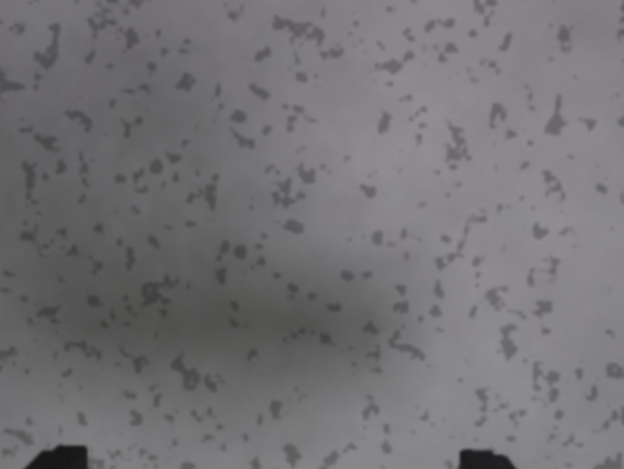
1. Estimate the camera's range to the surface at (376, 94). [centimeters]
Estimated at 26.9 cm.
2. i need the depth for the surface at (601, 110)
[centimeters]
Estimated at 27 cm.
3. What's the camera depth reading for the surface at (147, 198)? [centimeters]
Its depth is about 27.3 cm.
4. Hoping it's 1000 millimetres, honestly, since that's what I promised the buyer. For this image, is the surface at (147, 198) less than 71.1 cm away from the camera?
Yes
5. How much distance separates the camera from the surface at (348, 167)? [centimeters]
It's about 27.2 cm away.
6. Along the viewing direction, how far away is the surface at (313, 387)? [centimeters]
Estimated at 28.4 cm.
